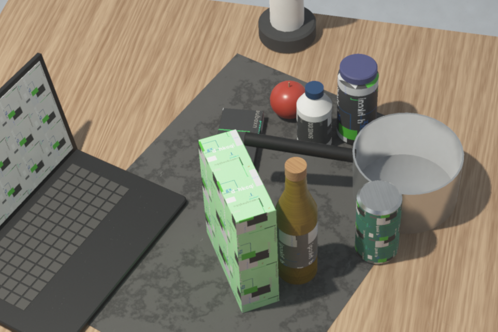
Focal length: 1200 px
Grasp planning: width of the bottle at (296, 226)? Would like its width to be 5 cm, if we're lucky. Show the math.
Depth ≈ 168.7 cm
Opposite edges: (276, 221), (317, 220)
Span in pixels = sqrt((317 - 276)^2 + (221 - 220)^2) = 41 px
Real span = depth * span in pixels / focal length = 168.7 * 41 / 1200 = 5.8 cm
